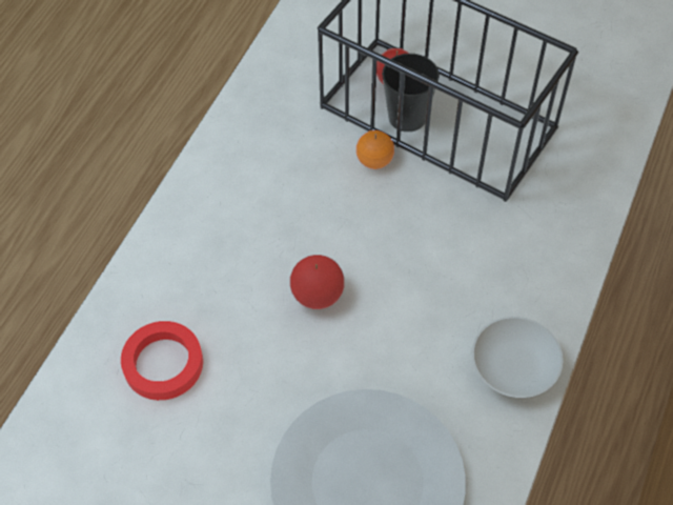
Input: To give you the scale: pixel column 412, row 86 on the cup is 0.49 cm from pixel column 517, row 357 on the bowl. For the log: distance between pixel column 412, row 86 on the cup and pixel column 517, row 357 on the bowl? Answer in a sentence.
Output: 0.49 cm can't be right. It looks like about 0.49 meters.
